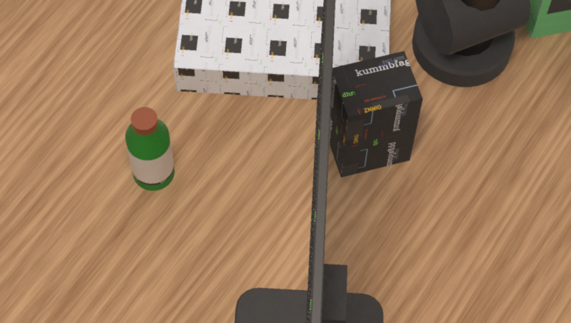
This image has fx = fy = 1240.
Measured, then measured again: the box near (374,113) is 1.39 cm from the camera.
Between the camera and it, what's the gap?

Roughly 1.39 metres. The 1.39 cm figure must have the wrong number or unit.

